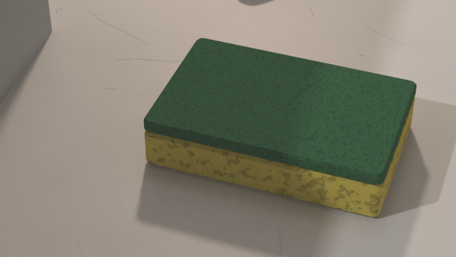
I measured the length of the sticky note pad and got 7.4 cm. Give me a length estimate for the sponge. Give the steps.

Distance from the camera ≈ 46.2 cm
Edge pixels: (161, 92), (401, 151)
Apparent size = √((401 − 161)² + (151 − 92)²) = 247 px
Focal length ≈ 1040 px
Actual size = distance from the camera × apparent size ÷ focal length = 46.2 × 247 ÷ 1040 = 11.0 cm
